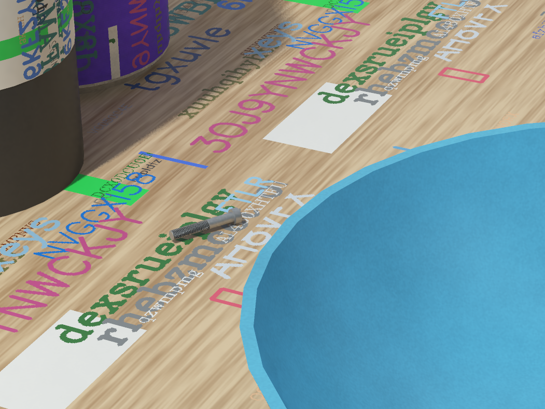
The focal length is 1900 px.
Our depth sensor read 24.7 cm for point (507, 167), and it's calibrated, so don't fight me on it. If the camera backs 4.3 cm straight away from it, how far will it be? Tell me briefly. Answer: Going by the figure you gave, it's 29 cm.
